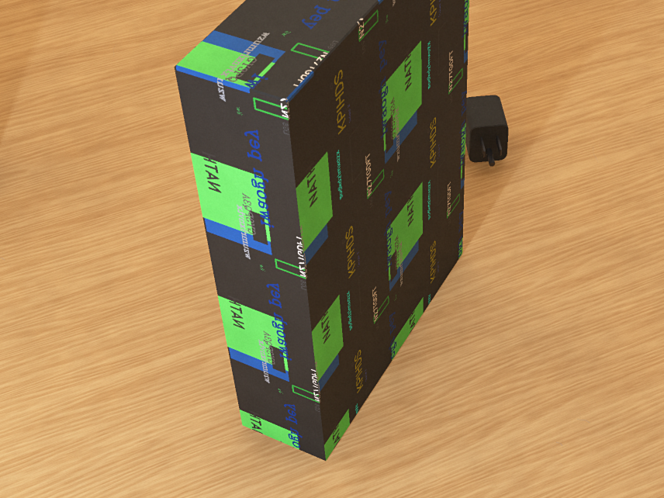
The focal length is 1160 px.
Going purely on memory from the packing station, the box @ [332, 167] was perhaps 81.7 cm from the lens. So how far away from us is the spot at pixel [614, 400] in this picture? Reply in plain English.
73.9 cm from the camera.
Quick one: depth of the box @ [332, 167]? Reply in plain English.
58.9 cm, roughly.
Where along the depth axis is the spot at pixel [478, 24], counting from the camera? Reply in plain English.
Maybe 104.4 cm.
